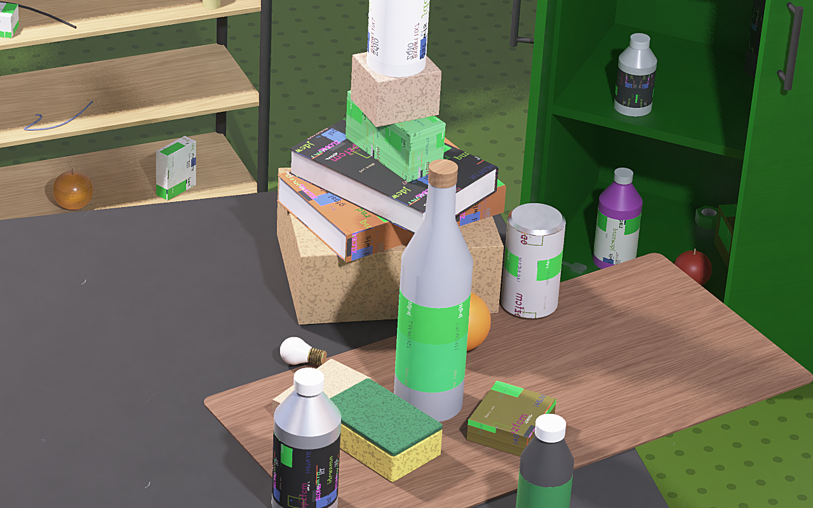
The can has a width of 0.07 metres.
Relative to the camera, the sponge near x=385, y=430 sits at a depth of 2.71 metres.
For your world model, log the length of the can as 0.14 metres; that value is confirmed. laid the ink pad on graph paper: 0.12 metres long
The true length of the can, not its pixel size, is 0.14 metres.
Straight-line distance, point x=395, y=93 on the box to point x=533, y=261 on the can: 0.26 metres.
